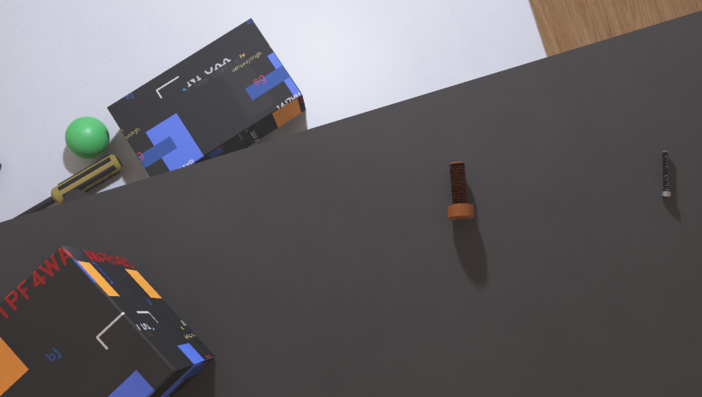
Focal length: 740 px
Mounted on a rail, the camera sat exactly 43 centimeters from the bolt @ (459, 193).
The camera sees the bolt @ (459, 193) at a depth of 43 centimeters.
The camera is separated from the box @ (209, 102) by 87 centimeters.
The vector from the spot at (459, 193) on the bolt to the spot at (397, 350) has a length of 10 centimeters.
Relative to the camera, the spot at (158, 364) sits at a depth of 33 centimeters.
